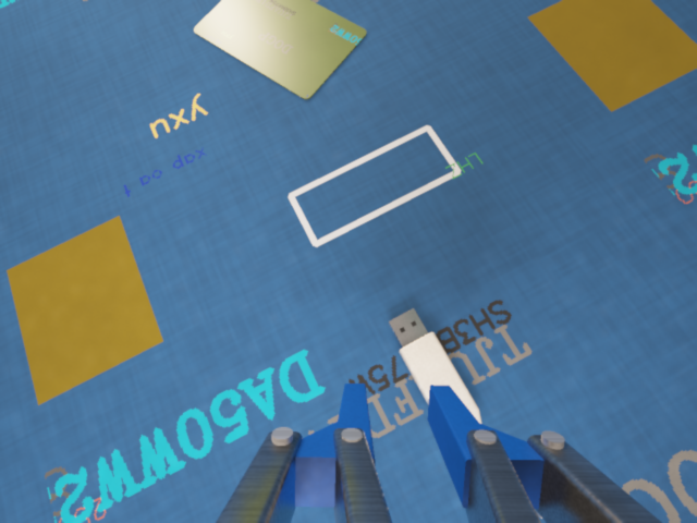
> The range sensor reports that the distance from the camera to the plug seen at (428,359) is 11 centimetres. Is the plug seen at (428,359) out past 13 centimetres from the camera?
no
